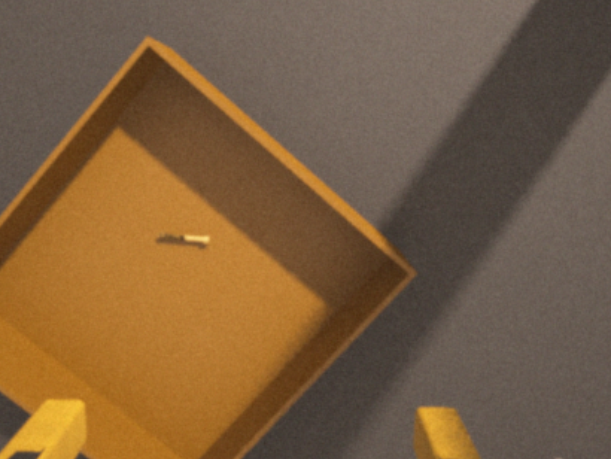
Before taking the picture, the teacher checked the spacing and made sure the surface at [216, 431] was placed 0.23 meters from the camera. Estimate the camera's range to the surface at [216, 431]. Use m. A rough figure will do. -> 0.23 meters
